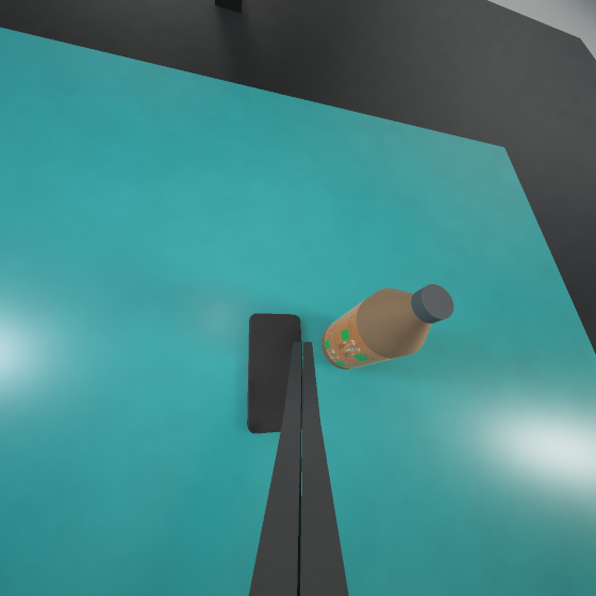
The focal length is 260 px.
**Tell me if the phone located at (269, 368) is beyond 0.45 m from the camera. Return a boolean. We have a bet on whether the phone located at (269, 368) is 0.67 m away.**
False

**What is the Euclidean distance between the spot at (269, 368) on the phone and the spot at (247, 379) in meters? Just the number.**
0.031

